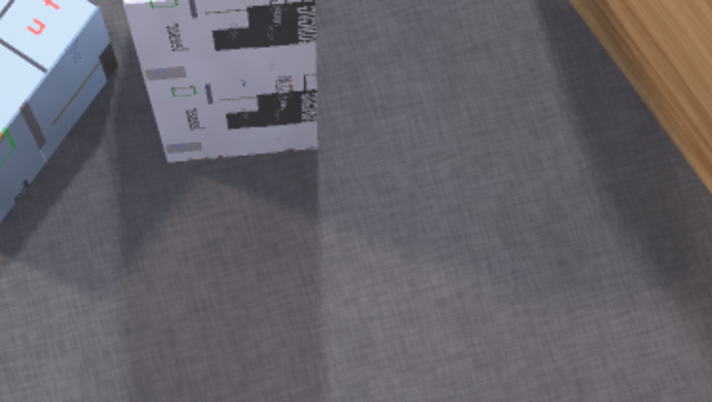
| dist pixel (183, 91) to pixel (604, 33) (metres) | 0.187 |
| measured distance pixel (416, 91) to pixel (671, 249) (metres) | 0.121 |
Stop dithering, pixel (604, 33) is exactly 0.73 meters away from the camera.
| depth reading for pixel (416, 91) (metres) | 0.733 |
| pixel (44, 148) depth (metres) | 0.71 |
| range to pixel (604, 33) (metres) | 0.73 |
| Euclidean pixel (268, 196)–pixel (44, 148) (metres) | 0.093 |
